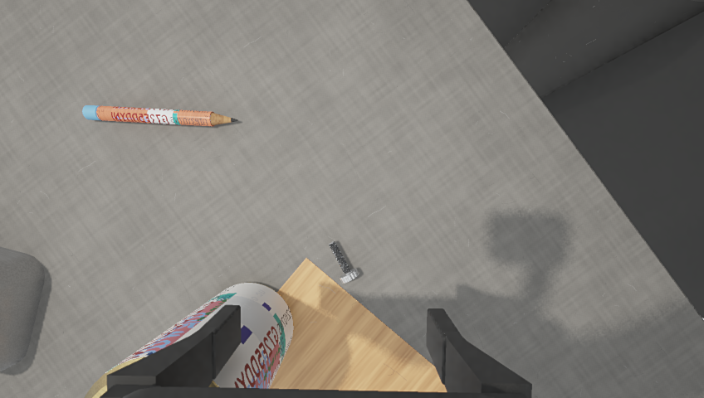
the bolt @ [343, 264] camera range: 239 mm
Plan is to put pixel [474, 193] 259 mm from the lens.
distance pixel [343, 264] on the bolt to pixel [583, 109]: 467 mm
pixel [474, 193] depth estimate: 246 mm
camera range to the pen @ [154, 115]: 240 mm
